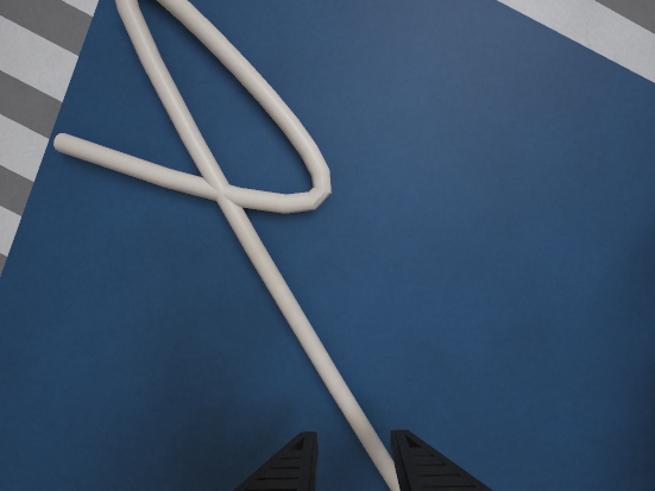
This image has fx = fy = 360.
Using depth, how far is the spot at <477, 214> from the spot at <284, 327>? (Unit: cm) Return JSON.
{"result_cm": 8.1}
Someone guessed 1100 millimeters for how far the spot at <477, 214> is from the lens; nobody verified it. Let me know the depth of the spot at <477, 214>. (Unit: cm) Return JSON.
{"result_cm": 12.5}
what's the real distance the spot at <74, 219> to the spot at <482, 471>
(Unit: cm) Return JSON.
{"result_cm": 18.1}
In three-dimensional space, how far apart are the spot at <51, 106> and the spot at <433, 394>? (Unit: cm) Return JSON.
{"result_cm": 17.3}
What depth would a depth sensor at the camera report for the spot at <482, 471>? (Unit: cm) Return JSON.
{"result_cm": 14.2}
